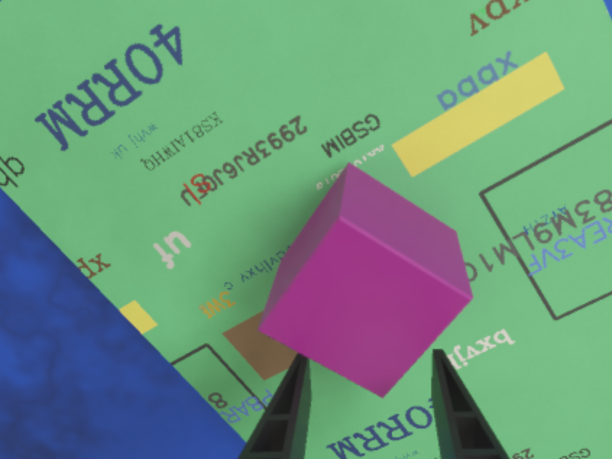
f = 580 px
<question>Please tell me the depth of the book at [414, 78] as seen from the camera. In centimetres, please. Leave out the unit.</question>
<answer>13.3</answer>
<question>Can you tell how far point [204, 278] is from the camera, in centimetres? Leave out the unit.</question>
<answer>16.4</answer>
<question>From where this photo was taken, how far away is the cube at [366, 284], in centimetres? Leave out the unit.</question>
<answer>11.9</answer>
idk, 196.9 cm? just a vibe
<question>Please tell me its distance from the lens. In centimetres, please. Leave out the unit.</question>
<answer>11.9</answer>
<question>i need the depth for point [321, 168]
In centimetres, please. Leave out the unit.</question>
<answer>14.5</answer>
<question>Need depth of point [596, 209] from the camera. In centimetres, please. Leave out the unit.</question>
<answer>14.1</answer>
